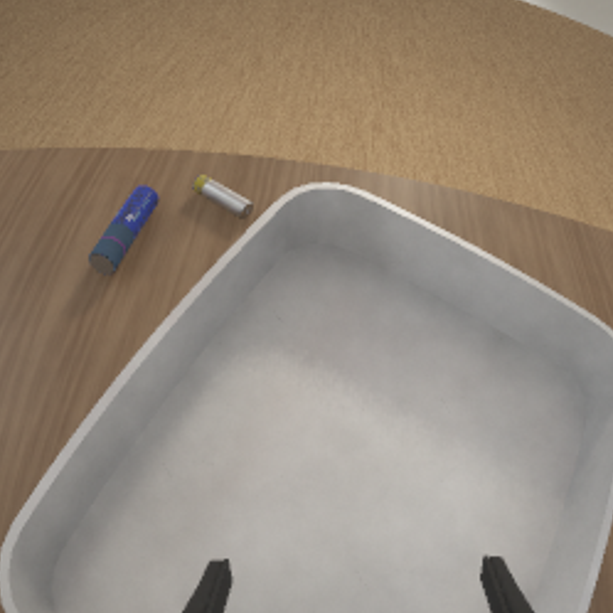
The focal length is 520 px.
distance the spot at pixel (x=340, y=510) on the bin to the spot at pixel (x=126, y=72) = 231cm.
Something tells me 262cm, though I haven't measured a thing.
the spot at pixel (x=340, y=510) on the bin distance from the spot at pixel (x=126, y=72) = 231cm.
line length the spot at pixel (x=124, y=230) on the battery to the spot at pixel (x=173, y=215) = 5cm.
